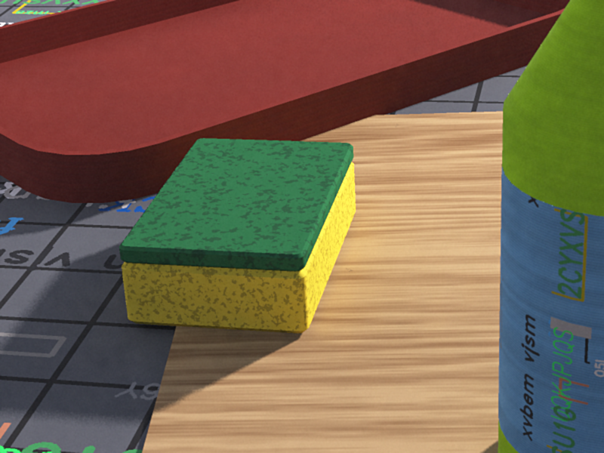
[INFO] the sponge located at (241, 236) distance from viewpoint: 17 inches
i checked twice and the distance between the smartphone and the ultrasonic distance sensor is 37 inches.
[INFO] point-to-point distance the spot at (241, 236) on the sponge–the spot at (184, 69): 10 inches
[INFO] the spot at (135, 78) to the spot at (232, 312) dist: 10 inches
